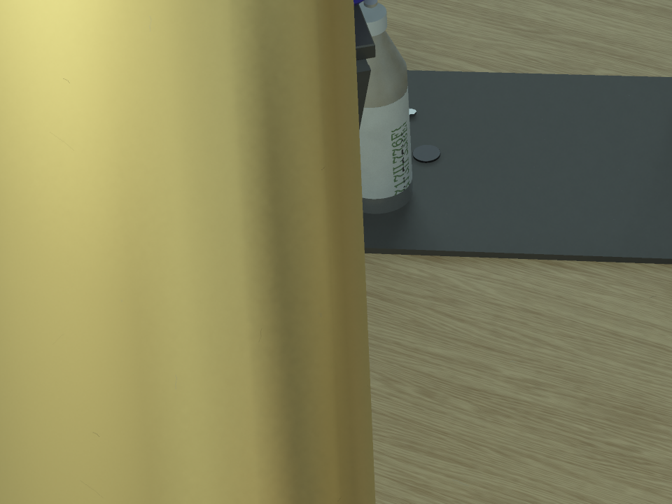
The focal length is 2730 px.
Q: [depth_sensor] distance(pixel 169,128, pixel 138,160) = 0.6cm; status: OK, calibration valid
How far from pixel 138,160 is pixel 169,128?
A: 0.6cm
